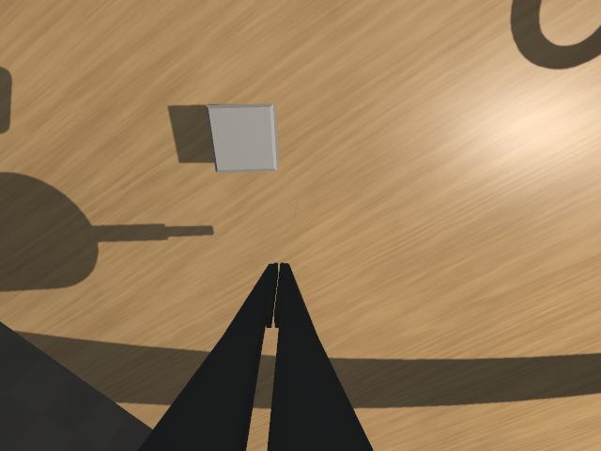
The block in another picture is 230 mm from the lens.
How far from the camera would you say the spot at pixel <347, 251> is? 169 mm
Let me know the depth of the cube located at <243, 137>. 113 mm
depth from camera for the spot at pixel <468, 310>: 192 mm
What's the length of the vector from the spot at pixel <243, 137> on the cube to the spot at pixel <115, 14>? 83 mm
